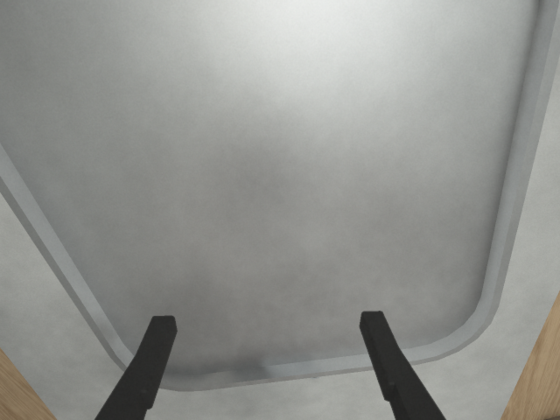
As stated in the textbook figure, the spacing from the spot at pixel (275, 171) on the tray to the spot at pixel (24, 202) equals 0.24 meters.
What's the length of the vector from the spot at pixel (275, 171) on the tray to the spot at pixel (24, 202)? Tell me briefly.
0.24 meters

